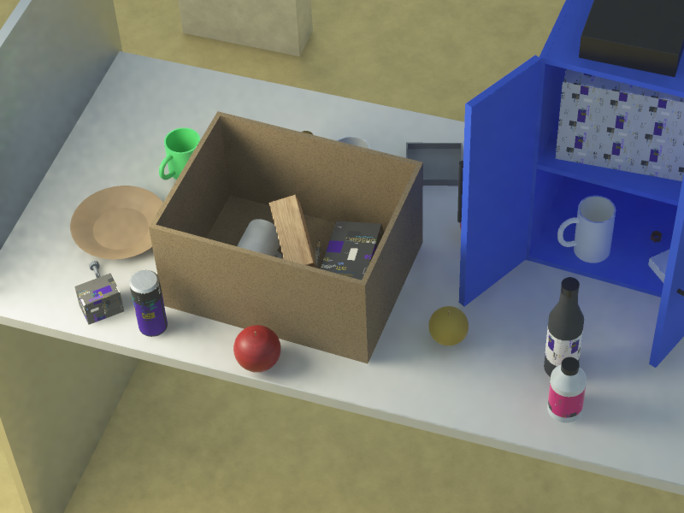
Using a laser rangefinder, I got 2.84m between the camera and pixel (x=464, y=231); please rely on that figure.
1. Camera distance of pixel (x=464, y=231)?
2.84m
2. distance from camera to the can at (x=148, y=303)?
approx. 2.9m
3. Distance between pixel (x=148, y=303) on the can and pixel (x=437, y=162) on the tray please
approx. 0.68m
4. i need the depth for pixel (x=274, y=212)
approx. 3m
